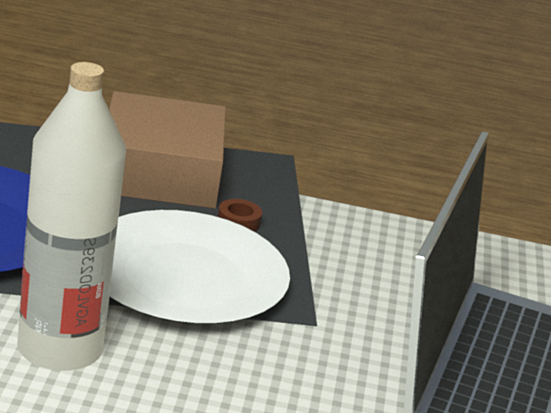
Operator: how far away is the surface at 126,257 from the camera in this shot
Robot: 1.59 meters.
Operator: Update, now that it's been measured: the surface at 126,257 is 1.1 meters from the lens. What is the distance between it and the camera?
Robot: 1.1 meters.
